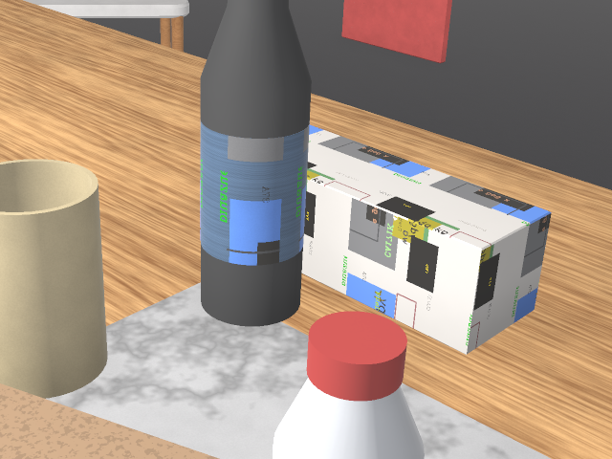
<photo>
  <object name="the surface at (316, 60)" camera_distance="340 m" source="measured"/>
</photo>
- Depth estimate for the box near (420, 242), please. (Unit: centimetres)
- 52.2cm
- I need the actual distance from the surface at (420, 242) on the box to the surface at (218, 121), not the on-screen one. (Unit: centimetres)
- 13cm
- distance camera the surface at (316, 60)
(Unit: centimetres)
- It looks closer to 344.9cm, so I'd double-check that 340 m.
